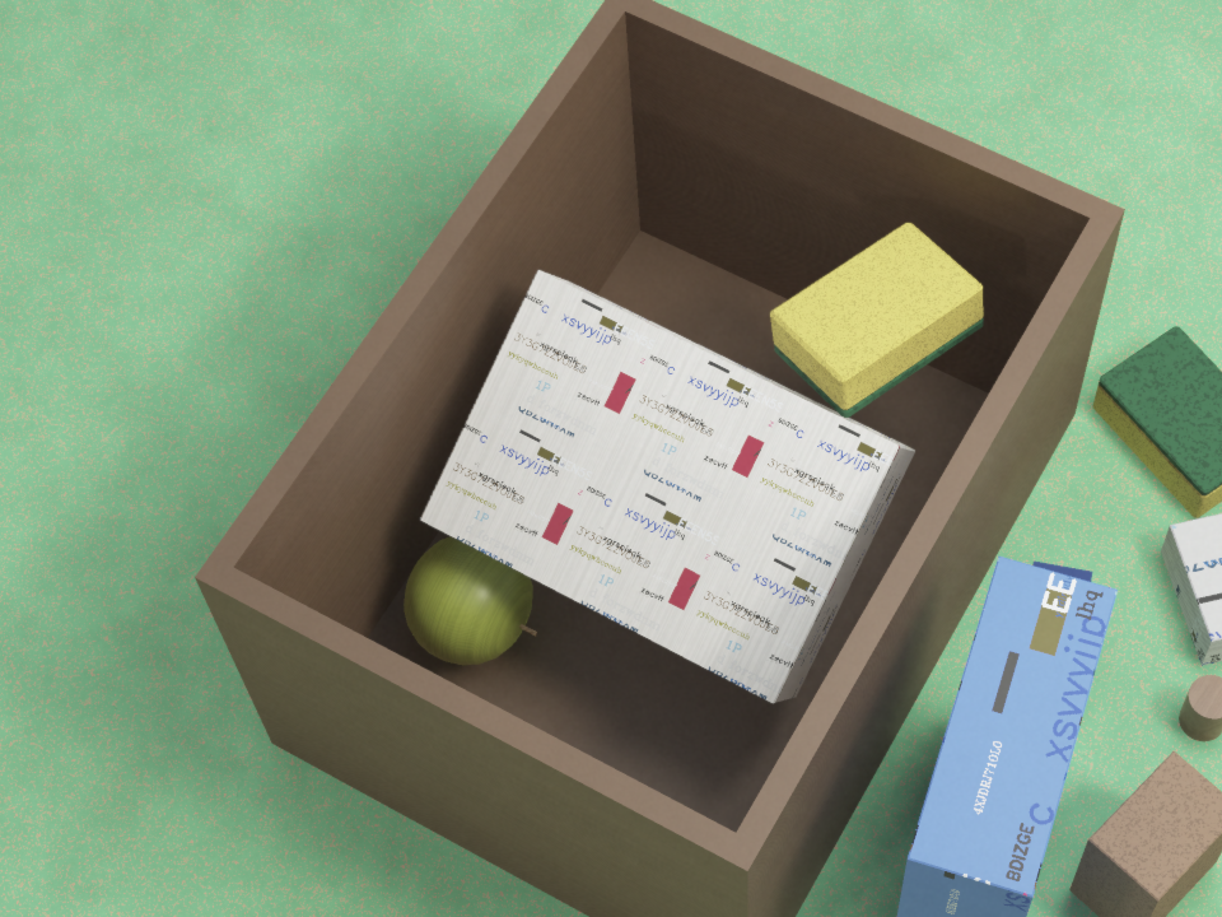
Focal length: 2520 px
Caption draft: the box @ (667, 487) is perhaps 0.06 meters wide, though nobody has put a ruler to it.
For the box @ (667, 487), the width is 0.15 meters.
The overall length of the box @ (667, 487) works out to 0.22 meters.
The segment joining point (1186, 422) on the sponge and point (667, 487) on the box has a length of 0.32 meters.
